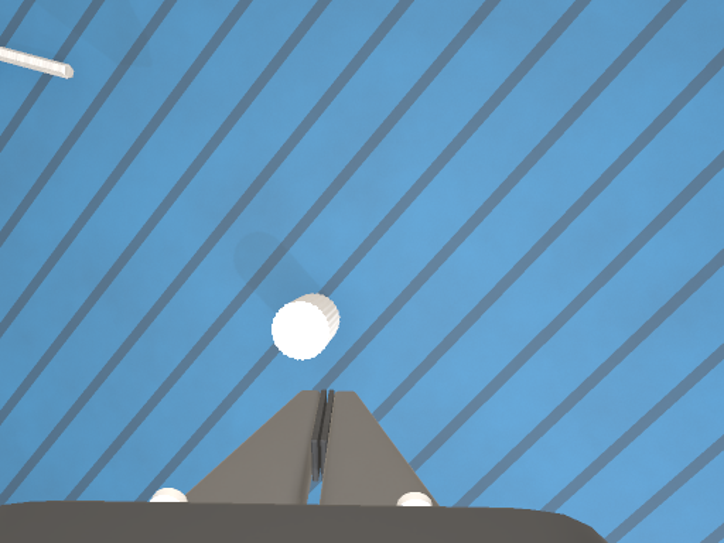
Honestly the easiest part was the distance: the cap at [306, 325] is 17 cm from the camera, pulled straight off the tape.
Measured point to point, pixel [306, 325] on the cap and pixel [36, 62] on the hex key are 19 cm apart.
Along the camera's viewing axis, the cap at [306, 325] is 17 cm out.
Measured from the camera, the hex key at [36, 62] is 20 cm away.
